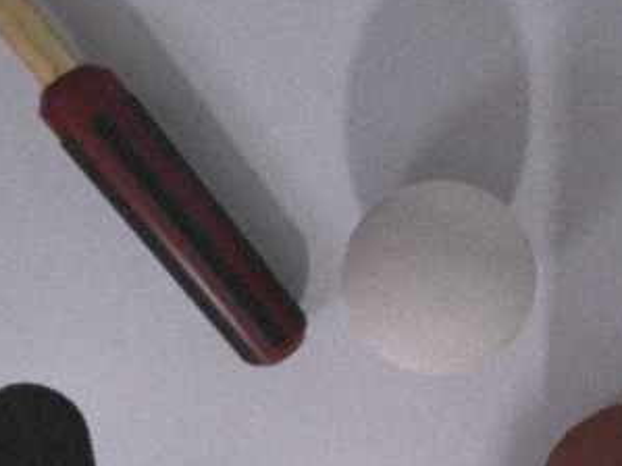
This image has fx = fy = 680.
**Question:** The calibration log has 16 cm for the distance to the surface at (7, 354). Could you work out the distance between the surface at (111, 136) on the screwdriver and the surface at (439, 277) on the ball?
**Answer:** roughly 6.2 cm

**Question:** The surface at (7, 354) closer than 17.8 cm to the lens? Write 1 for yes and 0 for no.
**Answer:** 1

